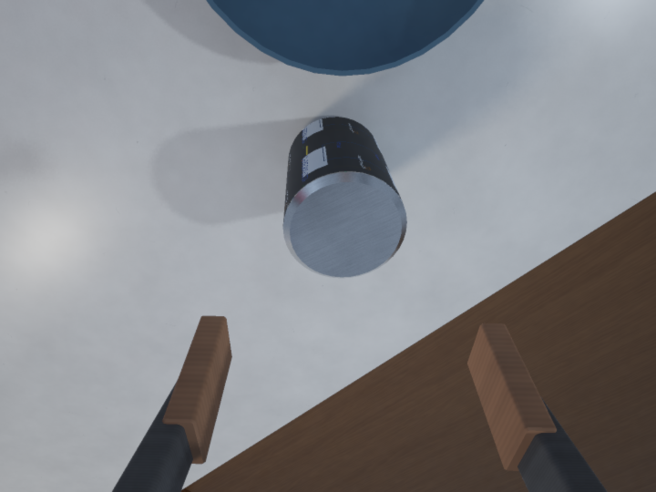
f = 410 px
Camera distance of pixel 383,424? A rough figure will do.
179 cm

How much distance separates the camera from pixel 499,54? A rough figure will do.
29 cm

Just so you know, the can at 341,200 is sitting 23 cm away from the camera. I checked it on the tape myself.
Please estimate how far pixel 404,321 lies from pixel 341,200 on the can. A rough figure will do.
25 cm

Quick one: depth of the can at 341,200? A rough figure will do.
23 cm

